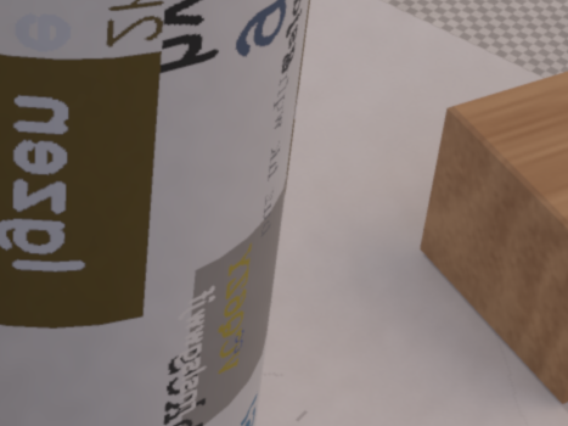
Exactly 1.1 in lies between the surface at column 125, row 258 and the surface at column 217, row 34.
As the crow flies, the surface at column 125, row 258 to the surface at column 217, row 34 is 1.1 in.
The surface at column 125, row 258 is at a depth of 8 in.
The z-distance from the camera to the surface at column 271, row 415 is 12.2 in.
